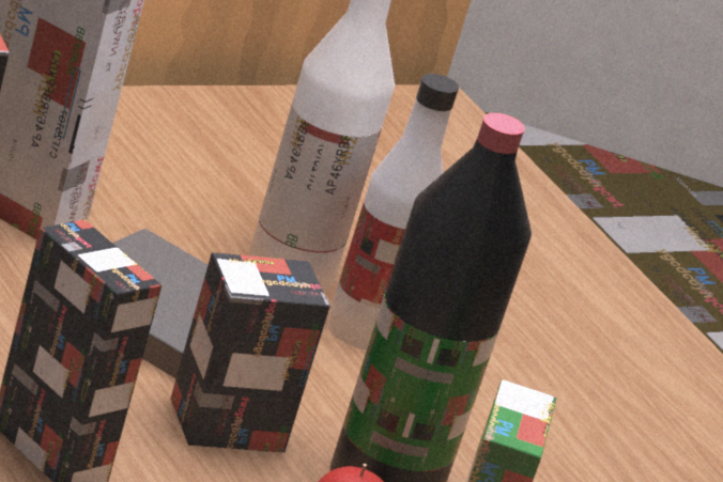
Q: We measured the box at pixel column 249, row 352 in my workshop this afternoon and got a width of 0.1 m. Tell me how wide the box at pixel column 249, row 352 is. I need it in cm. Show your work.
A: Actual size = 10.0 cm (as stated)
No estimate is needed, so the answer is 10.0 cm.
